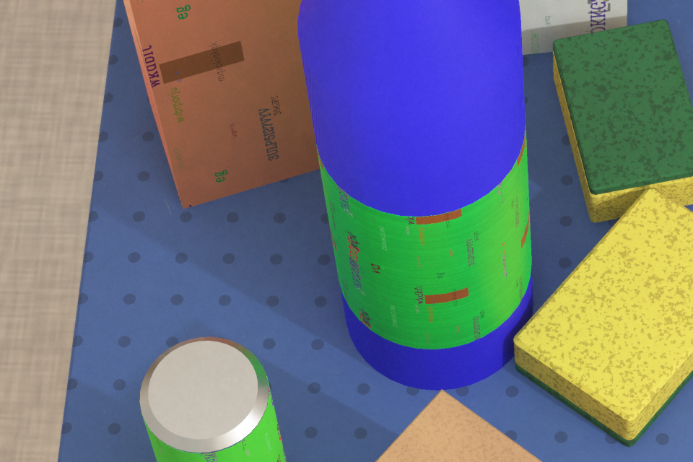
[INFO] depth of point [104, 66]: 2.378 metres
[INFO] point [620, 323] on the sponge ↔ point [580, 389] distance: 0.037 metres
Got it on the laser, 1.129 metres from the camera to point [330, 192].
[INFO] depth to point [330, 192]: 1.129 metres
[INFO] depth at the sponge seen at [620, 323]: 1.212 metres
